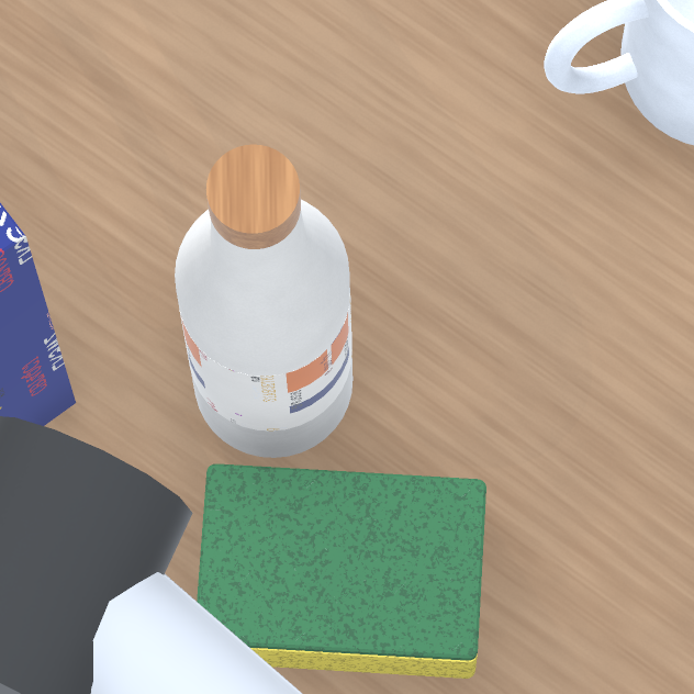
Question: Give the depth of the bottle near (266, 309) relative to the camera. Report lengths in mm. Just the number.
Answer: 1271

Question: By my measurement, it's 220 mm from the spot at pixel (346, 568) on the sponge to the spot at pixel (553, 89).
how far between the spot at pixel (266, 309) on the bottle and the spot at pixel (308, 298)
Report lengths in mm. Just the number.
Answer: 16

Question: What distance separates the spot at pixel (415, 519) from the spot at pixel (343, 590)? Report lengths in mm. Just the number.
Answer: 37

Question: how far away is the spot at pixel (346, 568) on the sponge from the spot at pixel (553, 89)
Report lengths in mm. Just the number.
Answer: 220

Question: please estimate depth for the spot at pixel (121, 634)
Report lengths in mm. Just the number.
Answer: 962

